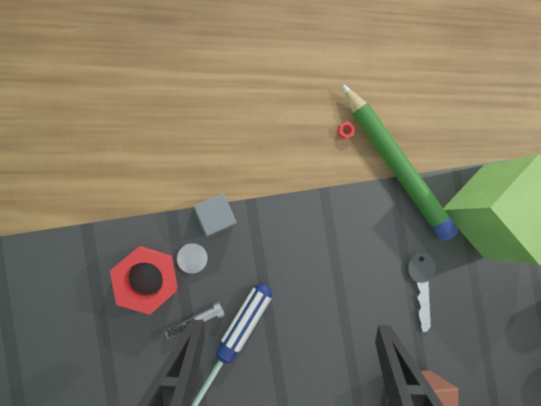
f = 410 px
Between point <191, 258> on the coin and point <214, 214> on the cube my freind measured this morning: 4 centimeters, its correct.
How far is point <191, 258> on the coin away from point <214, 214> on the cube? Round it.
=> 4 centimeters.
